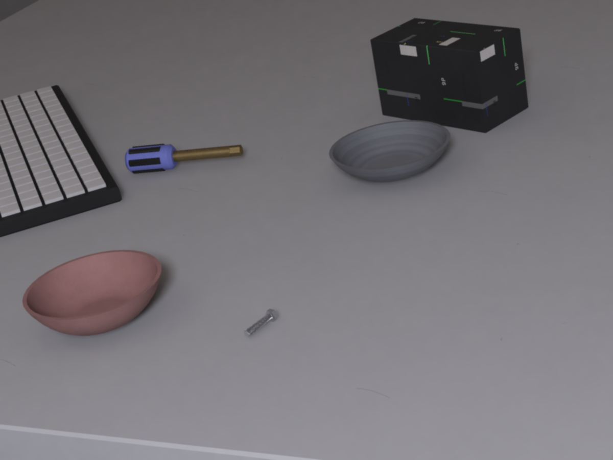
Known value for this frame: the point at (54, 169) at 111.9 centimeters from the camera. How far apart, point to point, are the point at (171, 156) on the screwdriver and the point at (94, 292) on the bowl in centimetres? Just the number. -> 23.2
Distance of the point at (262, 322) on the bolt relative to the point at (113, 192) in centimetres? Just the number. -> 29.4
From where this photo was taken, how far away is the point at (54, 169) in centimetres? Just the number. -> 111.9
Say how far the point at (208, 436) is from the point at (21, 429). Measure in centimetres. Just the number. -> 12.9
